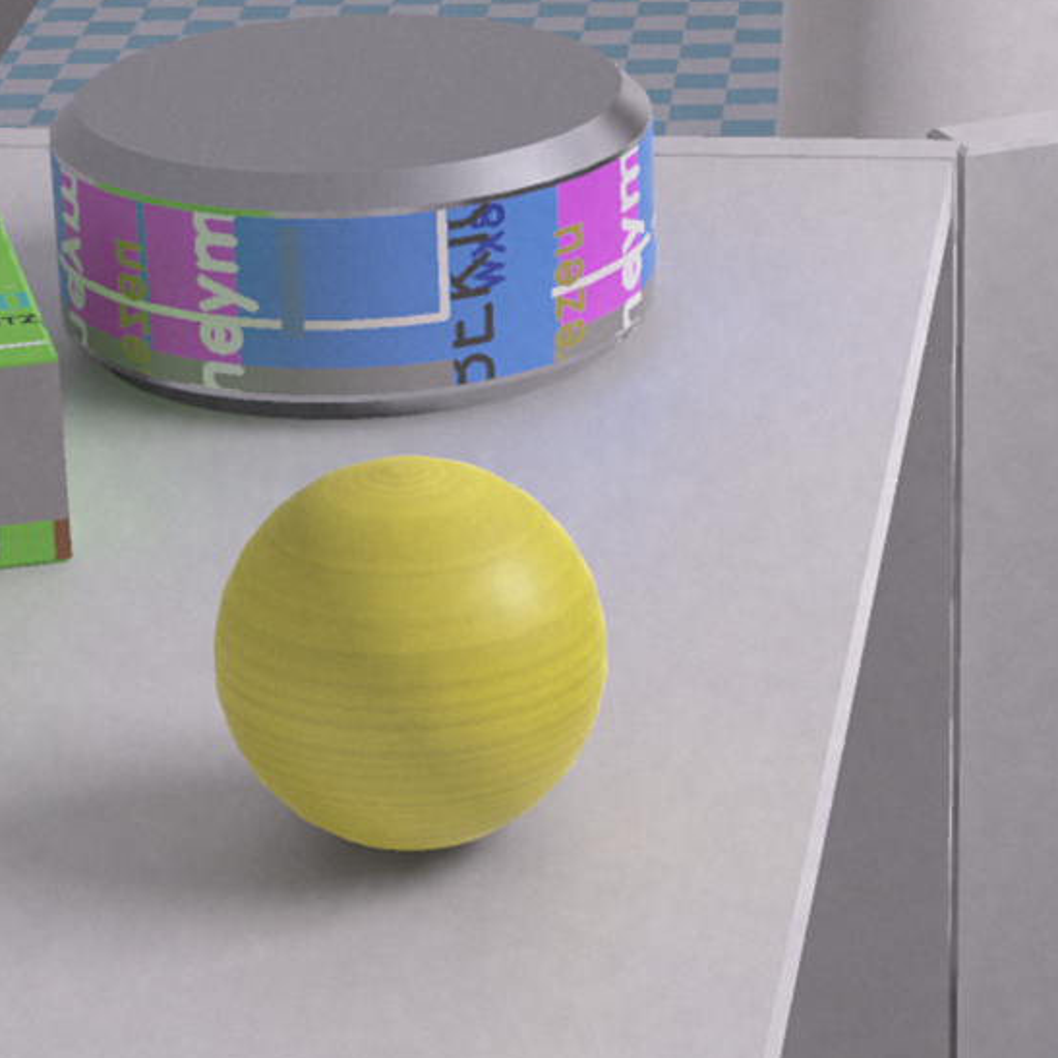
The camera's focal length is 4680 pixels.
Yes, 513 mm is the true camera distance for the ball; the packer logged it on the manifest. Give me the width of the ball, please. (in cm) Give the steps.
Distance ~ 51.3 cm (from the question)
Edges: (215, 653), (606, 653)
Size in the image = 606 - 215 = 391 px
True size = distance * size in the image / focal length = 51.3 * 391 / 4680 = 4.3 cm
